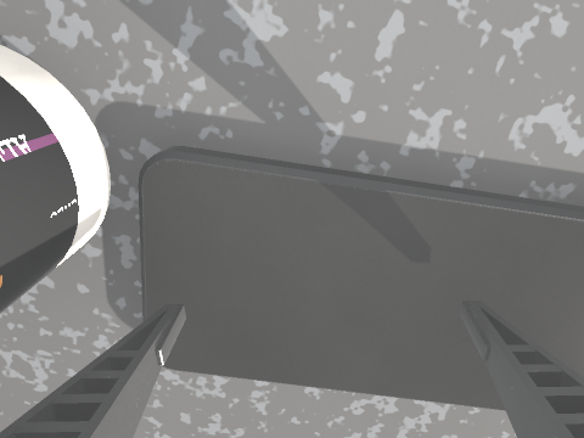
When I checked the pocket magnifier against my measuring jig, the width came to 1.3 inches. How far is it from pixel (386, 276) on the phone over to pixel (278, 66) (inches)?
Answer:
My estimate is 2.3 inches.
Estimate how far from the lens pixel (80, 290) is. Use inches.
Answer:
Approximately 5 inches.
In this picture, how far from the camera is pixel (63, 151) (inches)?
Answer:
3.7 inches, roughly.
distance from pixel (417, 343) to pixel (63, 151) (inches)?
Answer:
The distance is about 4 inches.
